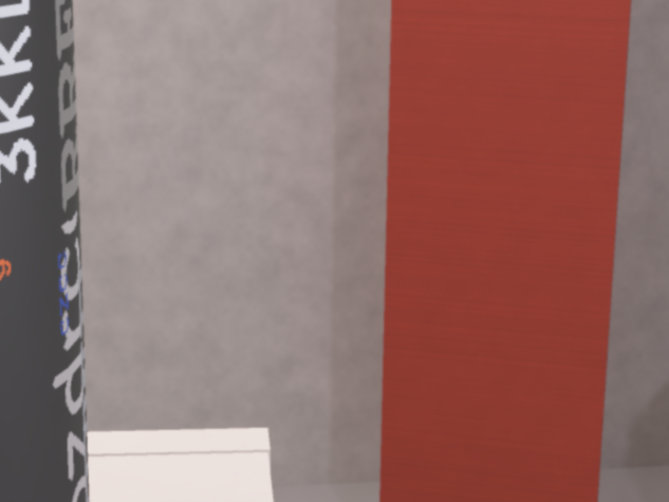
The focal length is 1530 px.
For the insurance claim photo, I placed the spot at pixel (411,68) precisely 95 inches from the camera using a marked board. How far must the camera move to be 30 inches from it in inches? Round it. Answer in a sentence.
It works out to 65 inches.
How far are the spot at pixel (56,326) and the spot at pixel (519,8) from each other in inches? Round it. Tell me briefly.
88 inches
